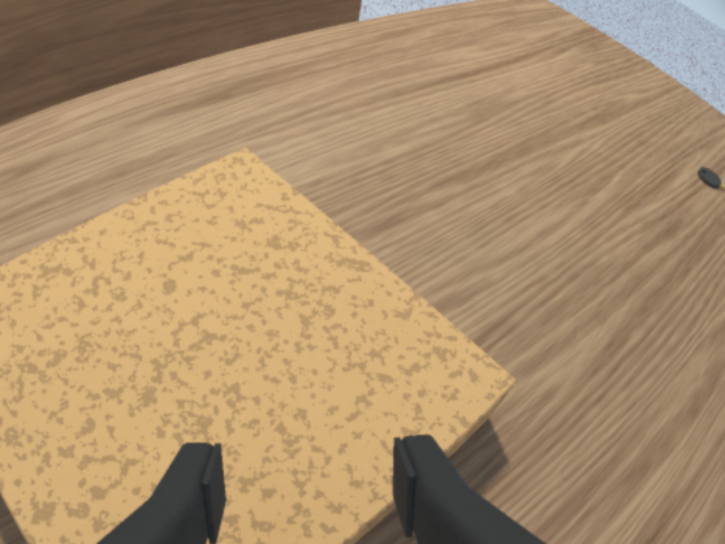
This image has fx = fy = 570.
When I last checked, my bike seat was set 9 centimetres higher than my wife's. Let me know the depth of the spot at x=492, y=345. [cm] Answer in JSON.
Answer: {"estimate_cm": 24.7}
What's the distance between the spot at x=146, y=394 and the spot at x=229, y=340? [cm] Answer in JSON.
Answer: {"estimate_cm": 3.5}
